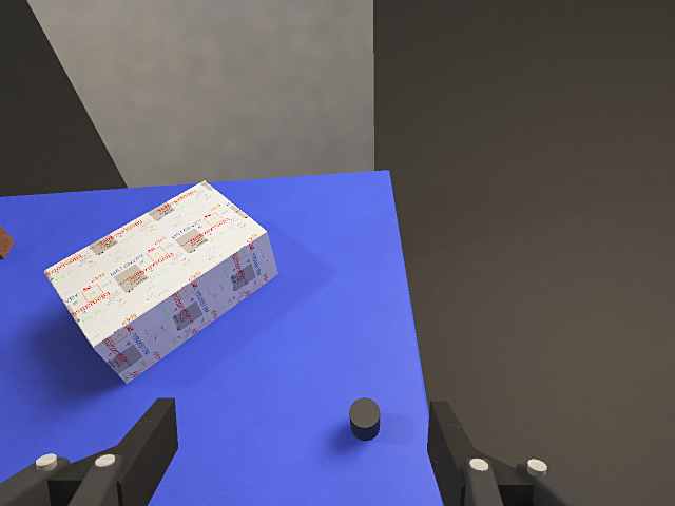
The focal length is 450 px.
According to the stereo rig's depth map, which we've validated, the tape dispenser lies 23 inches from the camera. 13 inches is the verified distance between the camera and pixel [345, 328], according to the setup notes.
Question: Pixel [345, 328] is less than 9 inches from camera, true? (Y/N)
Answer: N

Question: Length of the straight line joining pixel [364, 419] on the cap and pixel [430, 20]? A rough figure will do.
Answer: 82 inches

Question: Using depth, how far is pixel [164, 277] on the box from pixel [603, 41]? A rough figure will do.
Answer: 79 inches

